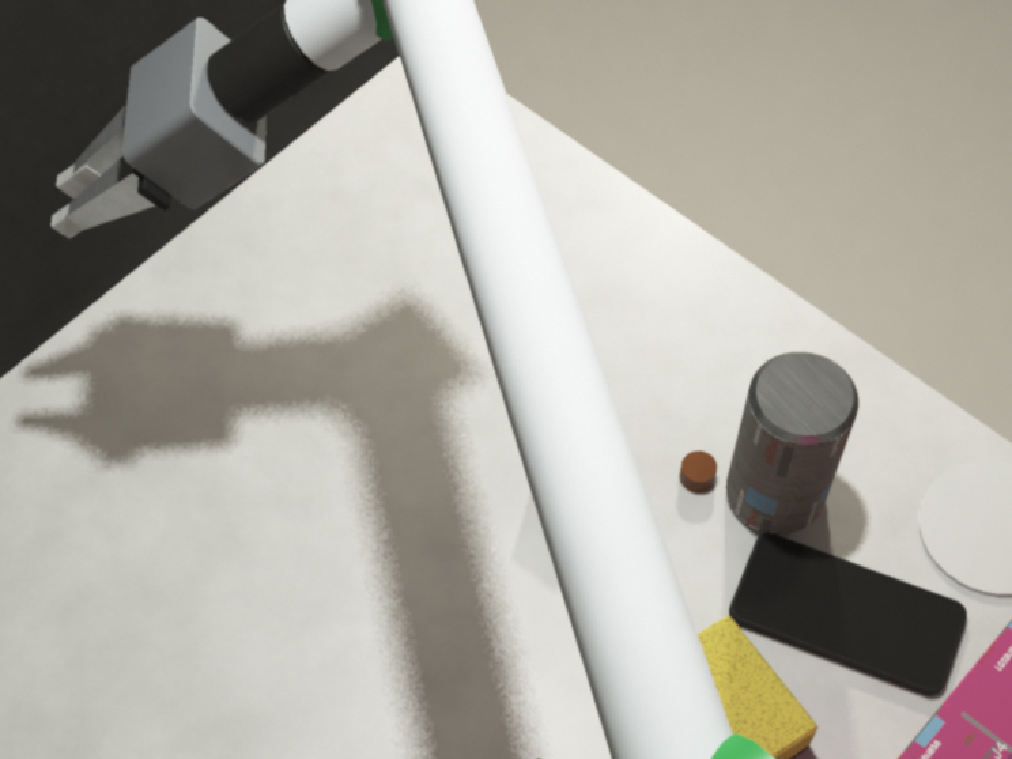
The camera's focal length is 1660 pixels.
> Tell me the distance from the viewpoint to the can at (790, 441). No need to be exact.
98 centimeters
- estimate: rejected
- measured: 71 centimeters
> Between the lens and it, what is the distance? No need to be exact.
71 centimeters
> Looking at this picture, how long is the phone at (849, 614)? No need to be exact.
10 centimeters
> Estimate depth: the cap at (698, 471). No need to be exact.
79 centimeters
